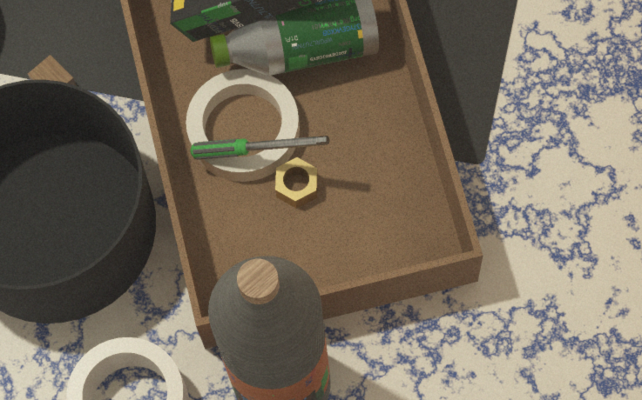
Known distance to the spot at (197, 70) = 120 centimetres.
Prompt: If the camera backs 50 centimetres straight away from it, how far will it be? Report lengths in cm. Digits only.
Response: 170

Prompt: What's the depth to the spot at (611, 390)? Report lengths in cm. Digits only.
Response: 110.3

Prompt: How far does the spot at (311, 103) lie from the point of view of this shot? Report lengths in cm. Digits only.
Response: 118.6

